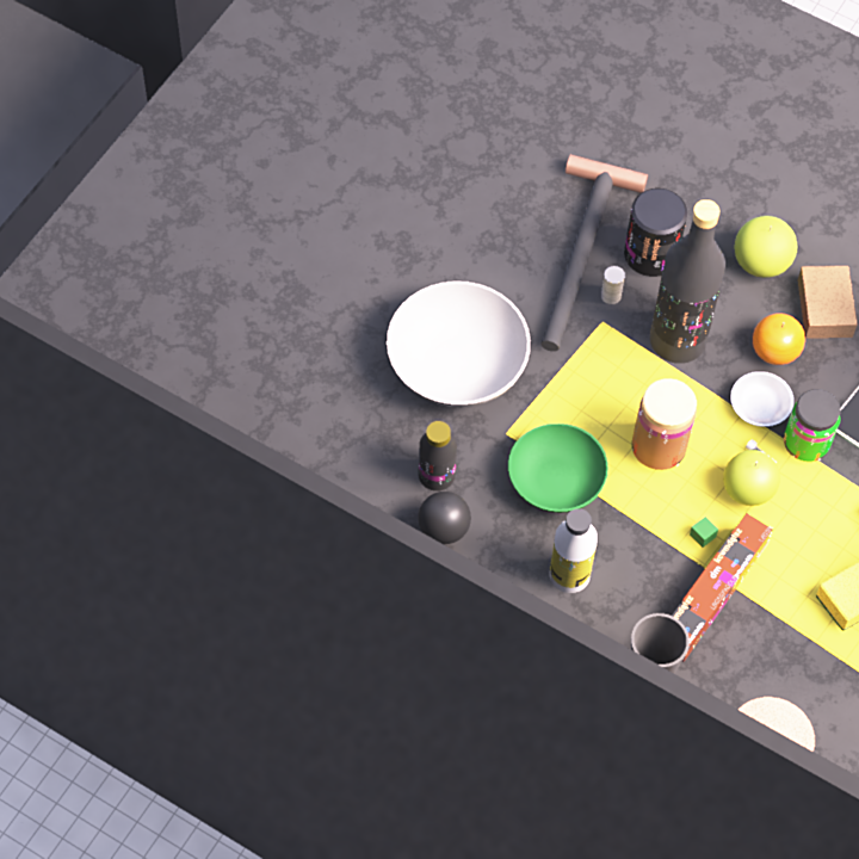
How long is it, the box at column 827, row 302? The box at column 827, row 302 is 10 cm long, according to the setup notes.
10 cm
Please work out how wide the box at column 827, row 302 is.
7 cm
